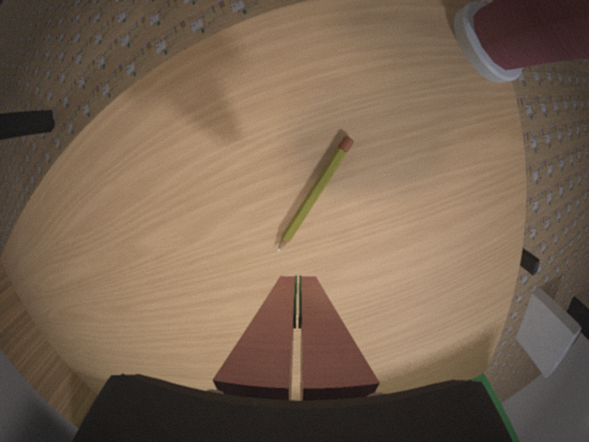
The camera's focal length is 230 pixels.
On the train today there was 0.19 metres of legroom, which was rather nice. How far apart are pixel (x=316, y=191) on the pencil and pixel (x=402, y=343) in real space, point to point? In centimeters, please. 23.5
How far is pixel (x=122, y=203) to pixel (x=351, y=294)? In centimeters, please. 26.5
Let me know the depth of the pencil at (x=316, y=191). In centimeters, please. 18.3
